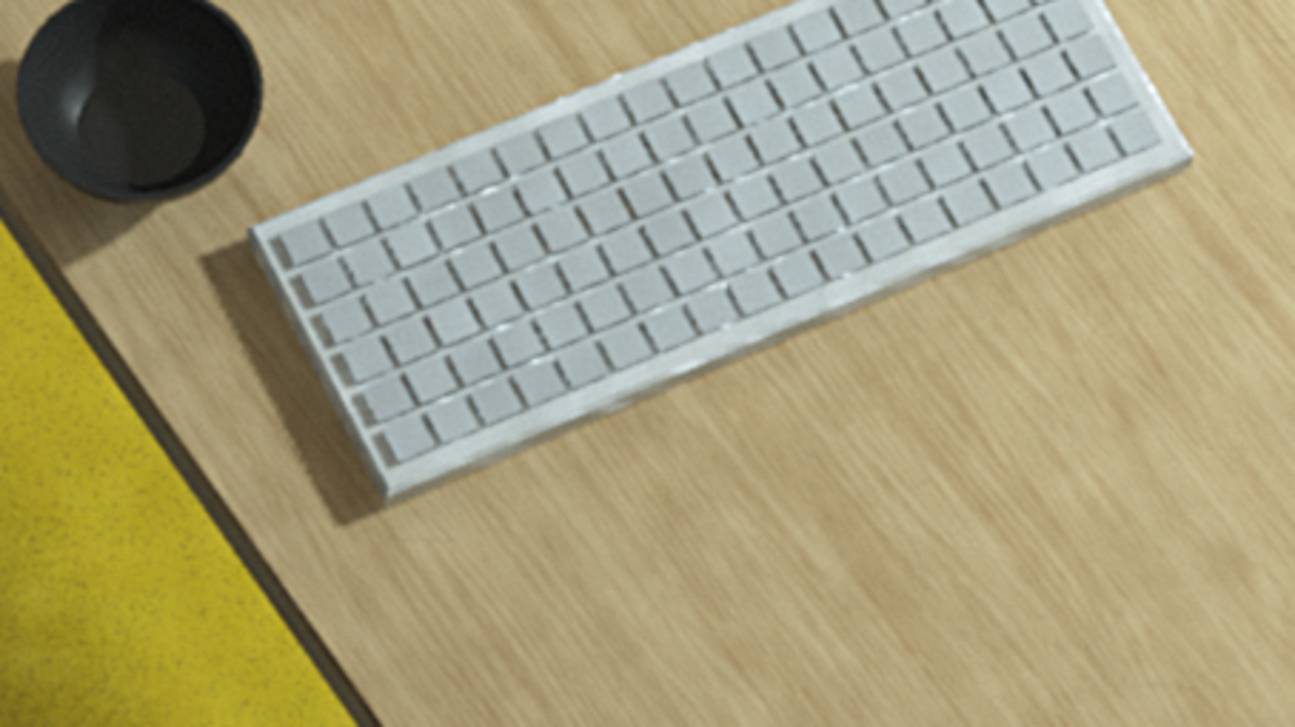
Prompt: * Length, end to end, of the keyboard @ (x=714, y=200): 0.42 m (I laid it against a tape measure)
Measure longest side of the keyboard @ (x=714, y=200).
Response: 0.42 m

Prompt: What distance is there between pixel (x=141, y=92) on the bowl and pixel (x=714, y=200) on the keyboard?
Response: 0.28 m

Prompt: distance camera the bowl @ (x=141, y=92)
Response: 3.45 m

